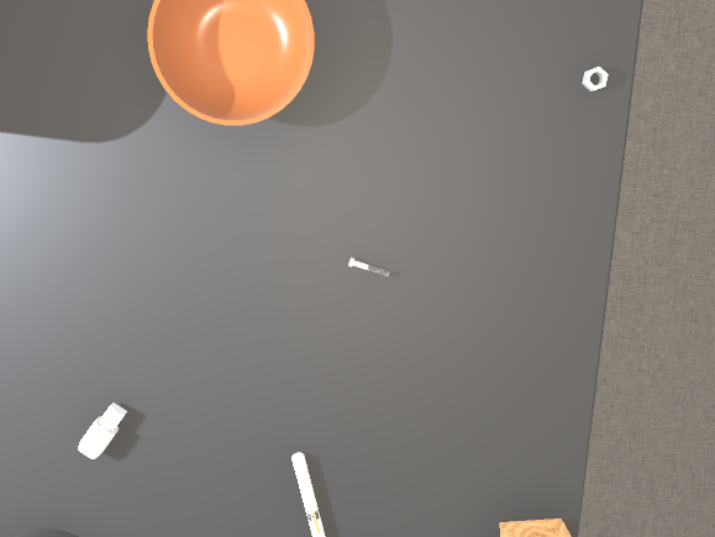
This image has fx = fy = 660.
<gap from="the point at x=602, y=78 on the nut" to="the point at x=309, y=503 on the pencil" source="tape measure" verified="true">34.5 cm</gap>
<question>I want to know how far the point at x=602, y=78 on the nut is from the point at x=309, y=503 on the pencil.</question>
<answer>34.5 cm</answer>
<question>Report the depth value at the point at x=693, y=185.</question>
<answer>111 cm from the camera.</answer>
